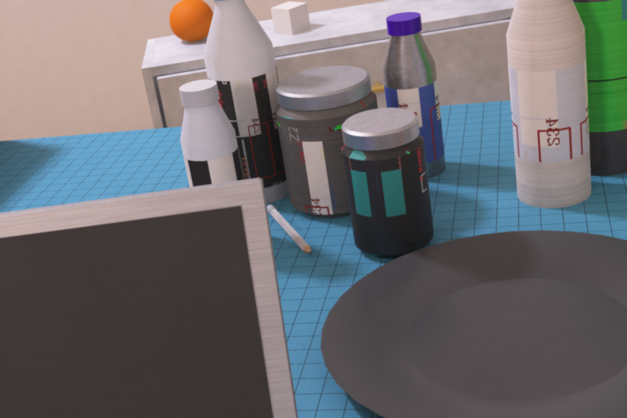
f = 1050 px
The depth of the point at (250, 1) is 3.791 m.
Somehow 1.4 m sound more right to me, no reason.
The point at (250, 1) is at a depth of 3.791 m.
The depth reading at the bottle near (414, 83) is 0.905 m.
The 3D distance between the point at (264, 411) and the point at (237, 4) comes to 0.537 m.
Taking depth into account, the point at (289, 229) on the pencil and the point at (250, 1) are 3.029 m apart.
